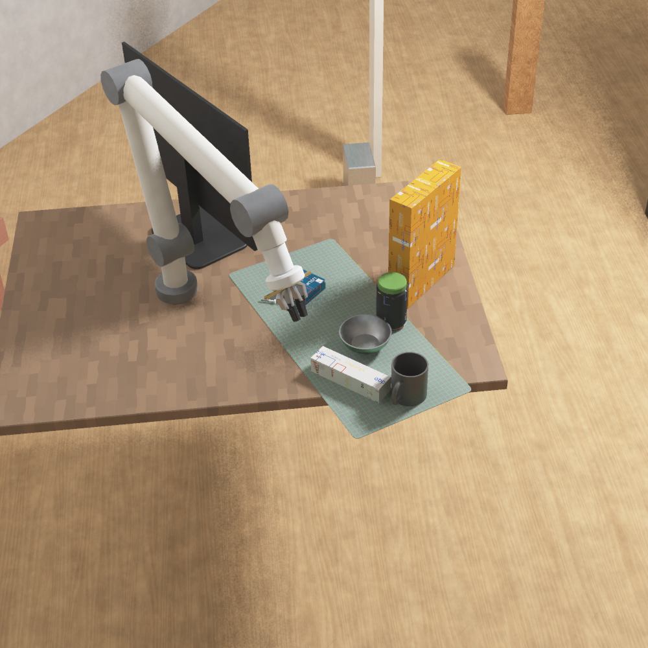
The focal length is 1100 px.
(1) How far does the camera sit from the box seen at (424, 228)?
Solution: 8.1 ft
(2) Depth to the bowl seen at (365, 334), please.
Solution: 8.2 ft
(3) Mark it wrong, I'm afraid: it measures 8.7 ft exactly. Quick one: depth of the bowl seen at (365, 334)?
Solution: 8.7 ft
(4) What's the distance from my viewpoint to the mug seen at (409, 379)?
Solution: 7.9 ft
